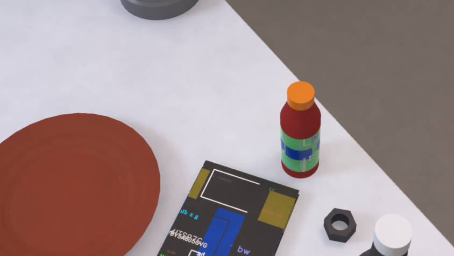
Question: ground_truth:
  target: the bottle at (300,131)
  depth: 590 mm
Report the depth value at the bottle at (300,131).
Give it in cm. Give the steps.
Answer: Distance = 59.0 cm (from the question)
Answer: 59.0 cm
